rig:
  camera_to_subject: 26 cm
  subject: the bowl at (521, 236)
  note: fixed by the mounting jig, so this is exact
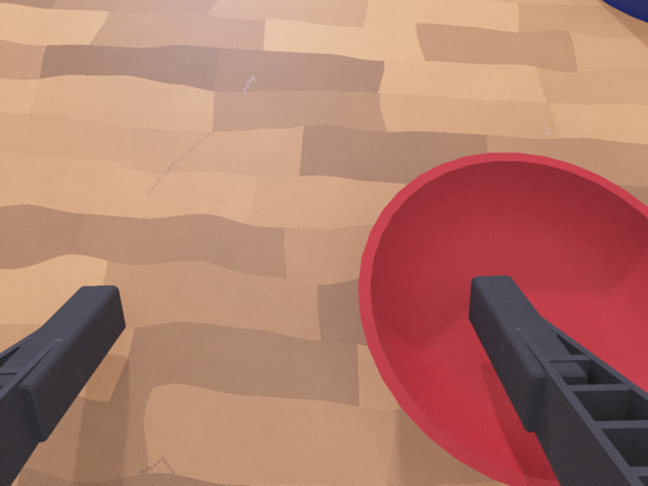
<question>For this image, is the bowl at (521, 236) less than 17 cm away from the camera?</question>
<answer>No.</answer>
